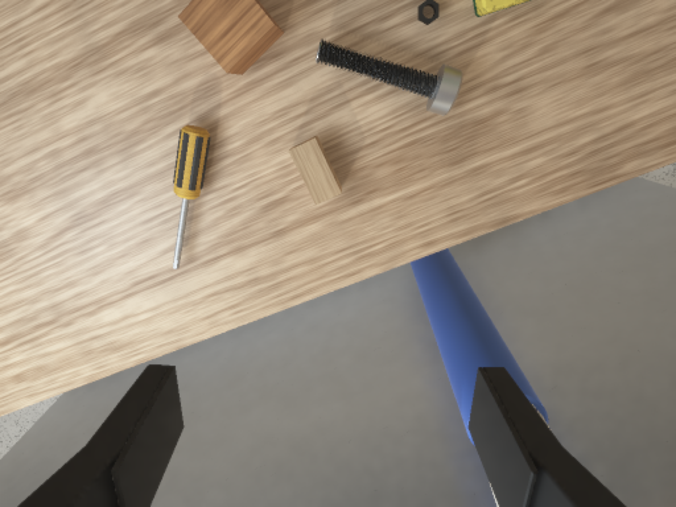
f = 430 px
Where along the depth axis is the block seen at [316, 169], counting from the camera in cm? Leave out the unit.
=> 38.2
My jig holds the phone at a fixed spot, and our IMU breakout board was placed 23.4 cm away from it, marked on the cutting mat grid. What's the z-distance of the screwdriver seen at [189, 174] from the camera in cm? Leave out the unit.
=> 38.7
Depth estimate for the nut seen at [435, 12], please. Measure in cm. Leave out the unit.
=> 35.1
